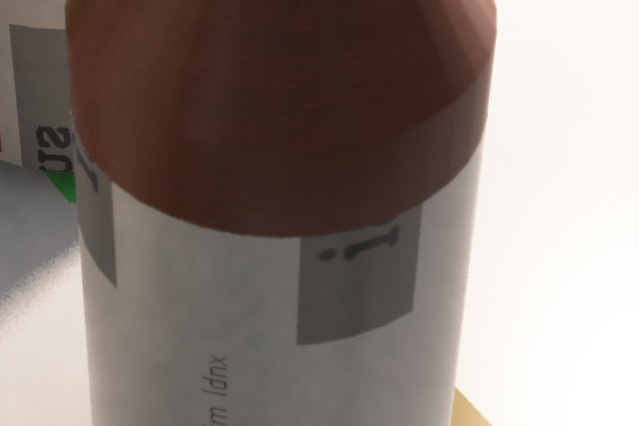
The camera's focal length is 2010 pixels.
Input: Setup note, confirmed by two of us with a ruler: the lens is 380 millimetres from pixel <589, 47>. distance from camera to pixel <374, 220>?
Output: The camera is 231 millimetres from pixel <374, 220>.
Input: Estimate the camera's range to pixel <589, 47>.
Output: 380 millimetres, as you mentioned.
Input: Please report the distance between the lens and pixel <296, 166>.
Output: Depth: 222 millimetres.
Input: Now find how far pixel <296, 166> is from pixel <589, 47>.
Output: 169 millimetres
